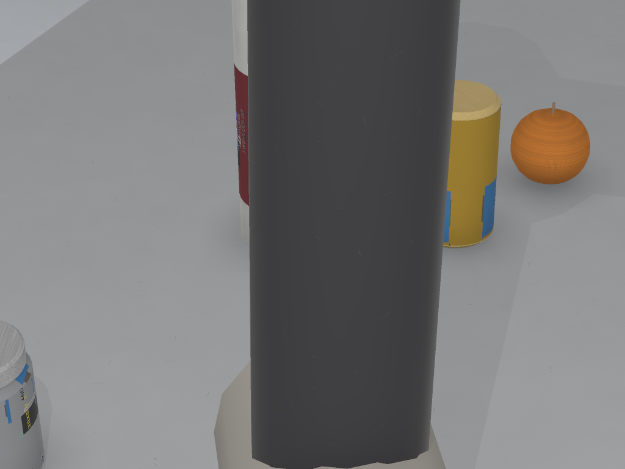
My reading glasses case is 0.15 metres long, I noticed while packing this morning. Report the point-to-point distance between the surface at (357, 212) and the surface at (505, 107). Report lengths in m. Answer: 0.874 metres
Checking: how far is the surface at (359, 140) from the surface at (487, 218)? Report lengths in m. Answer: 0.656 metres
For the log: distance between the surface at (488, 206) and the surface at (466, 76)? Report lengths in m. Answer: 0.317 metres
